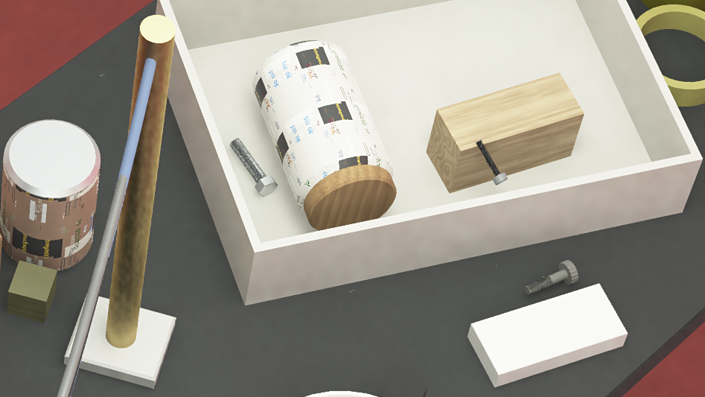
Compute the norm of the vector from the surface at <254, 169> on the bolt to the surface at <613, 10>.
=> About 34 centimeters
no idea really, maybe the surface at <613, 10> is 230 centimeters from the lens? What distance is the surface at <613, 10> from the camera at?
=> About 246 centimeters
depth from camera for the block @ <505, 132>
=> About 237 centimeters
